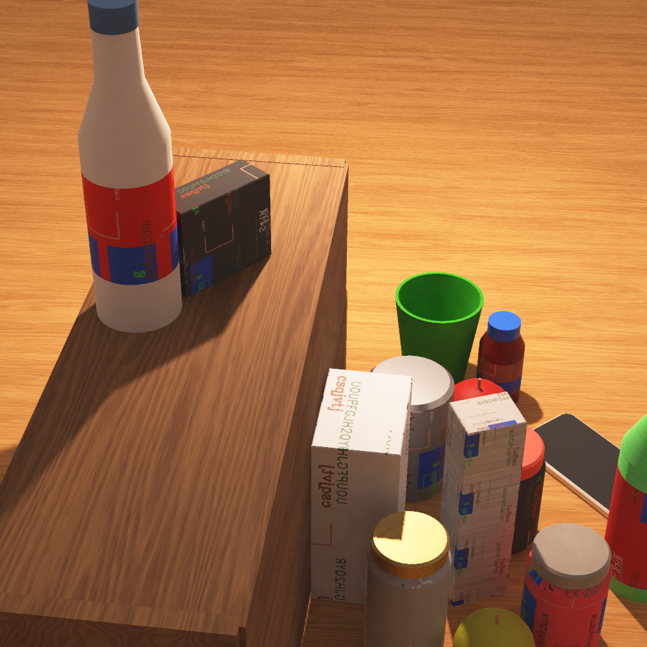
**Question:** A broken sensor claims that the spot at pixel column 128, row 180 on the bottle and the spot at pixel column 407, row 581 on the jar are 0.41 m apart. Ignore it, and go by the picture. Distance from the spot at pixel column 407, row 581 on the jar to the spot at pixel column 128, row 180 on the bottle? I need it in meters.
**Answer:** ~0.34 m.

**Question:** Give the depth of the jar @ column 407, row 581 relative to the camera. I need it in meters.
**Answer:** ~0.98 m.

